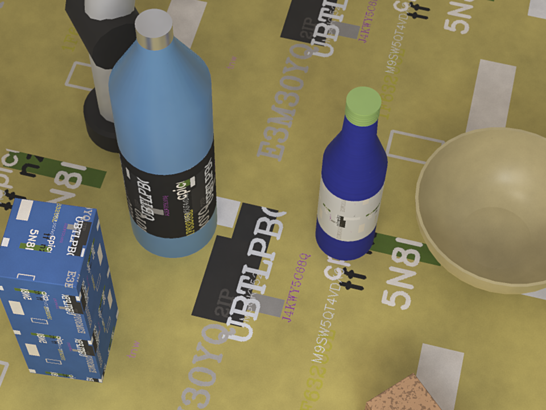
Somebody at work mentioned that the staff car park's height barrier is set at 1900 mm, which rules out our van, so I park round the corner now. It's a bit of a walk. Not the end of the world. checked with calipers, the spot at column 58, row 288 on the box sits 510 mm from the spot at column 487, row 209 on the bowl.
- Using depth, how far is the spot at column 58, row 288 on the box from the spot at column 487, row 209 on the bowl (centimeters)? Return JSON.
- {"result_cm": 51}
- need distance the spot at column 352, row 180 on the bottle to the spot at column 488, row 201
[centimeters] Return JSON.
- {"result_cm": 23.2}
